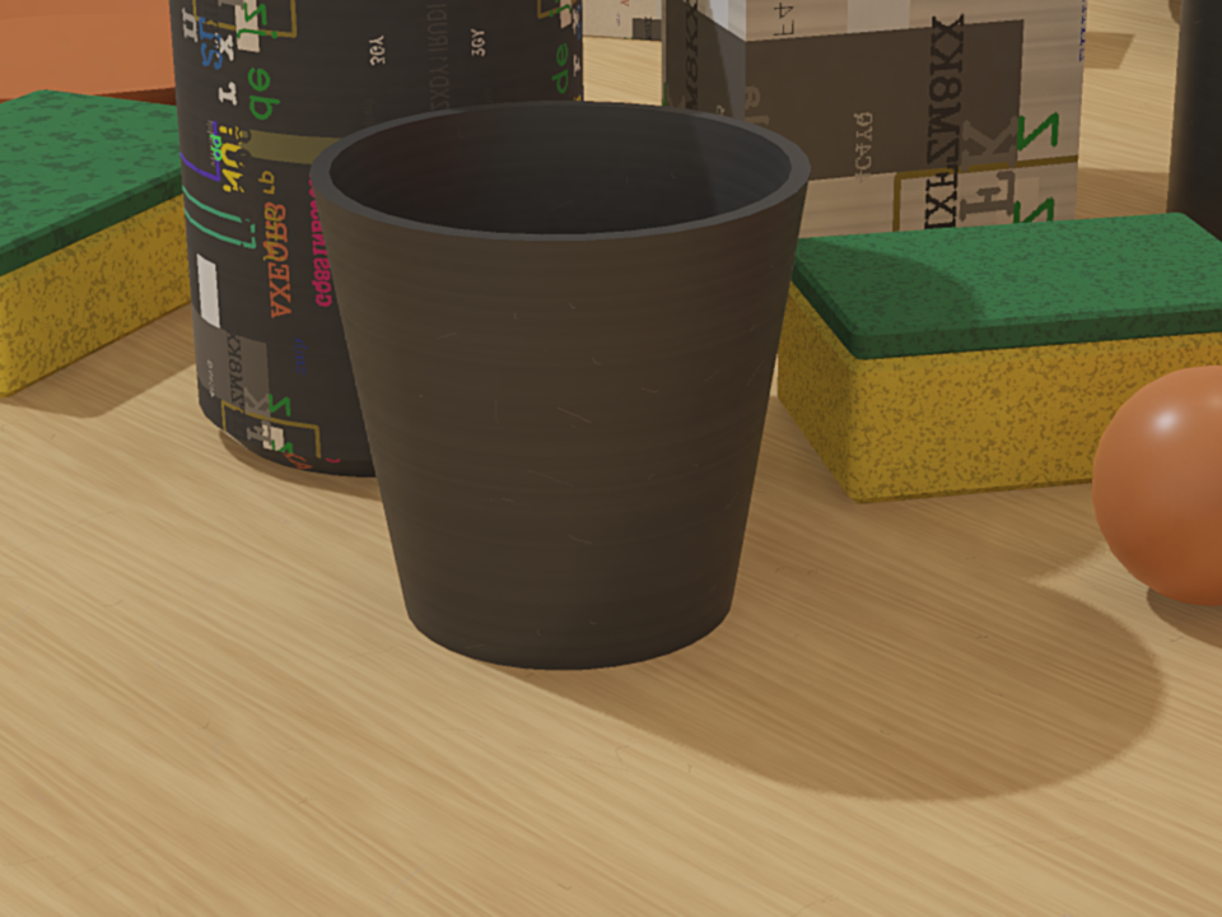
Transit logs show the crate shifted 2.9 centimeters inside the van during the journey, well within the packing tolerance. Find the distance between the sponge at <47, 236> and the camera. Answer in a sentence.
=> Its depth is about 53.1 centimeters.
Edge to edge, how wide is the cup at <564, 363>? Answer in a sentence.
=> That'd be about 6.5 centimeters.
